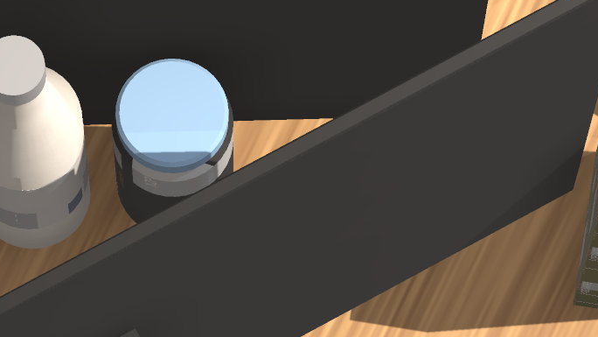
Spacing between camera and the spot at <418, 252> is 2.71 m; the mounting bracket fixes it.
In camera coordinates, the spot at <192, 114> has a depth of 2.71 m.
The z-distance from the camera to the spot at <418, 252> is 2.71 m.
